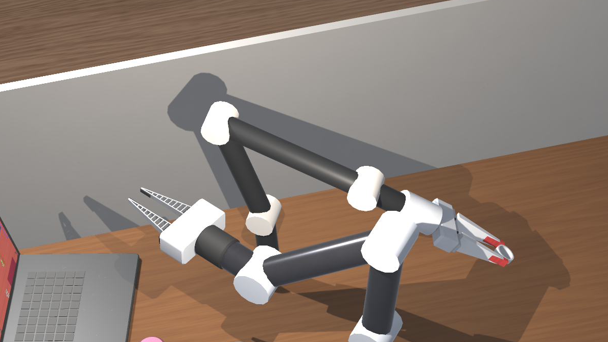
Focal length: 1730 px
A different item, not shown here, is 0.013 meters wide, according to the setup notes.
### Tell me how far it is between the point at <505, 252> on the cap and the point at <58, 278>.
The distance is about 0.87 meters.

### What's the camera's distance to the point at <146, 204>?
It's 3.58 meters away.

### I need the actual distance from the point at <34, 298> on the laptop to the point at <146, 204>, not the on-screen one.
roughly 0.38 meters

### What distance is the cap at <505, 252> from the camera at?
3.1 meters or so.

